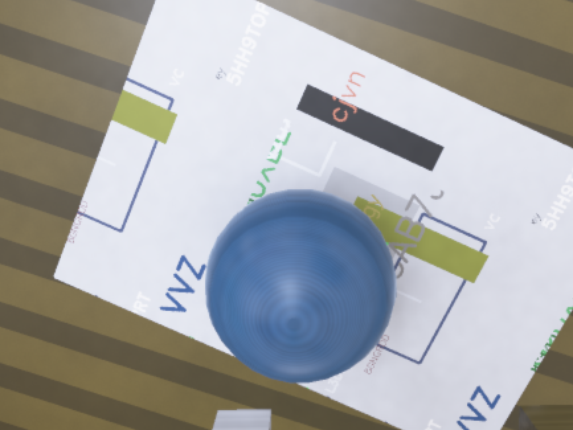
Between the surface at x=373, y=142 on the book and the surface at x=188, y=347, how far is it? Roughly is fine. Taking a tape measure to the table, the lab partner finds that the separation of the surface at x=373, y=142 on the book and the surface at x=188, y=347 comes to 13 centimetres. 13 centimetres
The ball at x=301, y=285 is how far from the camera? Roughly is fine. approx. 17 centimetres
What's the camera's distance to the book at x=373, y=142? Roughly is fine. approx. 22 centimetres
